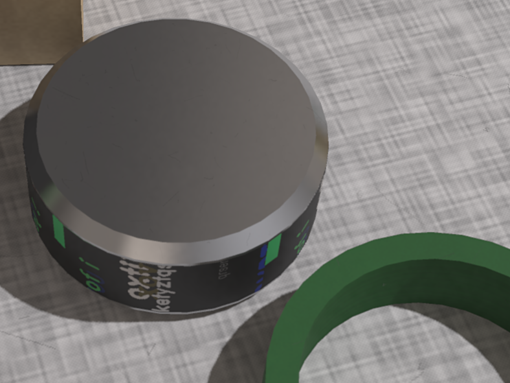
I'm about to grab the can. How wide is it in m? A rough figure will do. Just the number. 0.08
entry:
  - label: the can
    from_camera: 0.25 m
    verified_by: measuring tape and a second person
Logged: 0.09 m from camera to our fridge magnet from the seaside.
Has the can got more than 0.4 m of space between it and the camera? no
